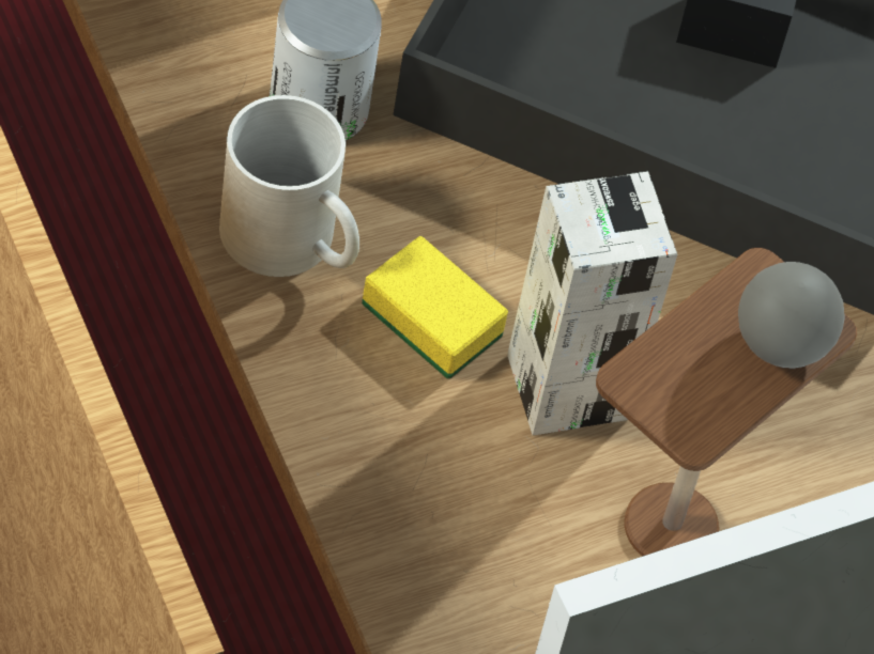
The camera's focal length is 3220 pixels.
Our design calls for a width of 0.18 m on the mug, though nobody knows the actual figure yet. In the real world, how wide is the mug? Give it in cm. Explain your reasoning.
Distance ≈ 224.6 cm
Edges: (222, 194), (340, 177)
Apparent span = √((340 - 222)² + (194 - 177)²) = 119 px
Actual span = distance · apparent span / focal length = 224.6 · 119 / 3220 = 8.3 cm
